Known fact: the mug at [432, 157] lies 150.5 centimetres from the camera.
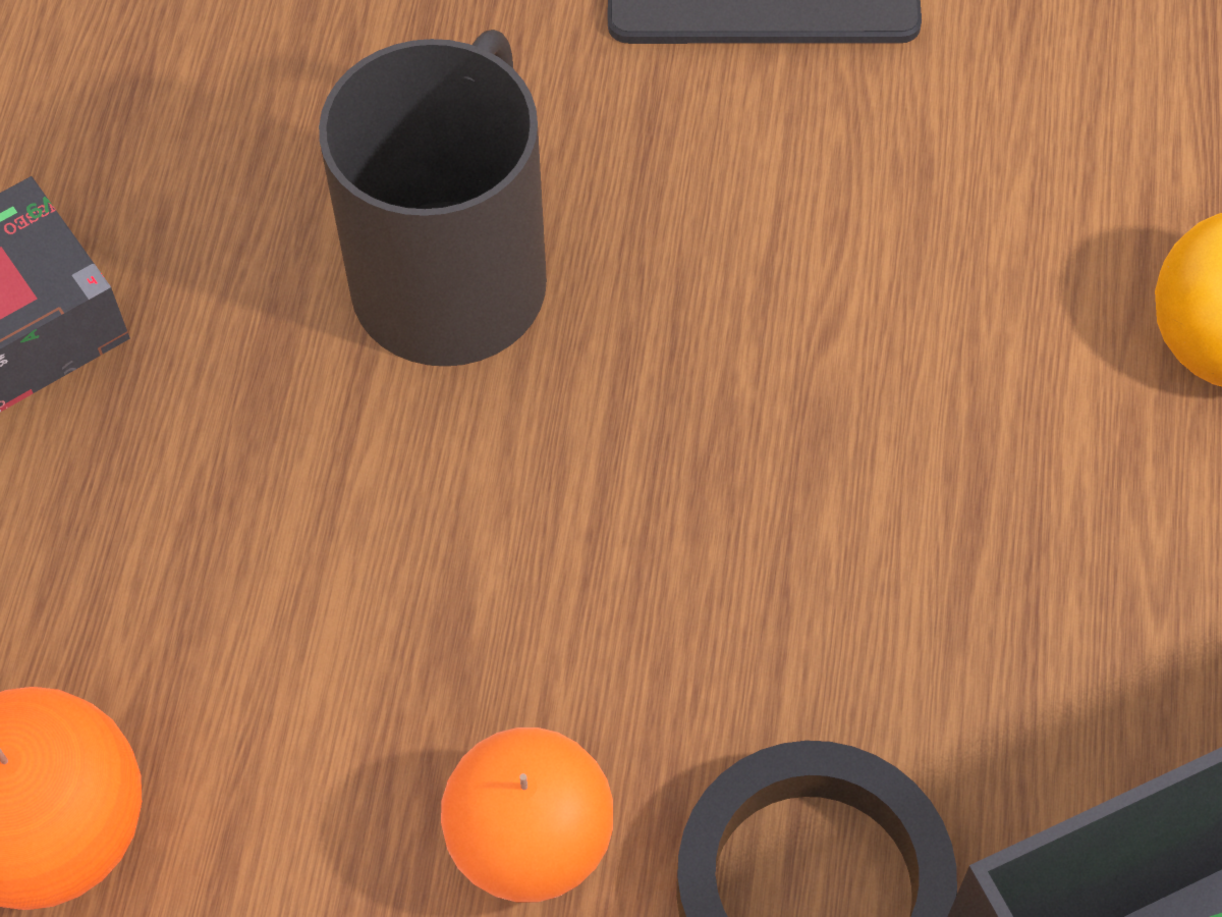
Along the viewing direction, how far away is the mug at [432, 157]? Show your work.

Distance from the camera = 150.5 cm, as given
Answer: 150.5 cm
